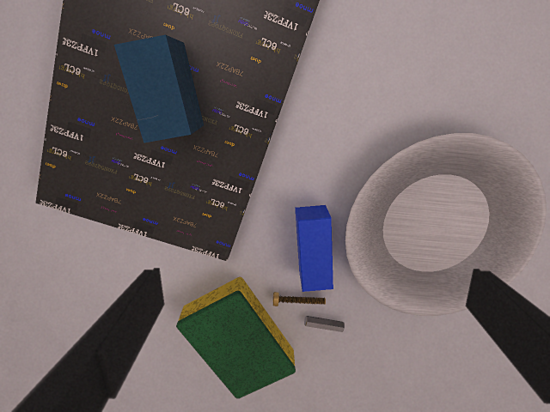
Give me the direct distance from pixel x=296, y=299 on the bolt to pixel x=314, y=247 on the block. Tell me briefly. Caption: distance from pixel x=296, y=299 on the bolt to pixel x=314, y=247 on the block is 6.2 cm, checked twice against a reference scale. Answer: I get 6.2 cm.
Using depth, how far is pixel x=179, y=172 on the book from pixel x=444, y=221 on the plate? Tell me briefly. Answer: I get 20.3 cm.
